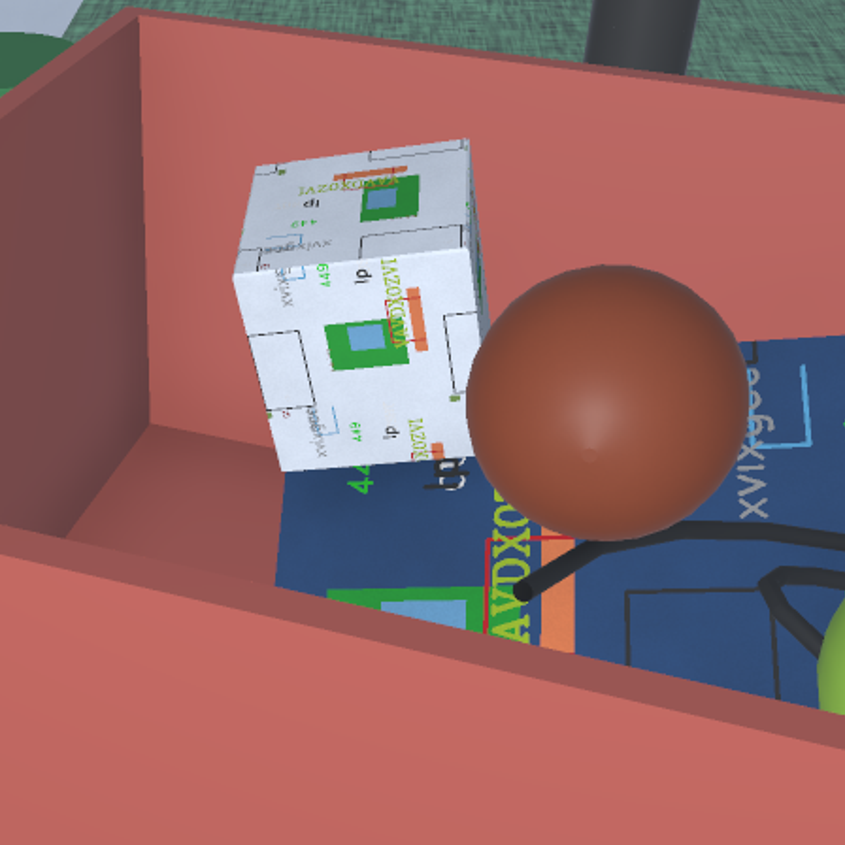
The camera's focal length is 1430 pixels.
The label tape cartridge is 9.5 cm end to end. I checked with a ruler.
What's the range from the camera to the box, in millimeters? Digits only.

408

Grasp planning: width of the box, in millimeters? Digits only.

70

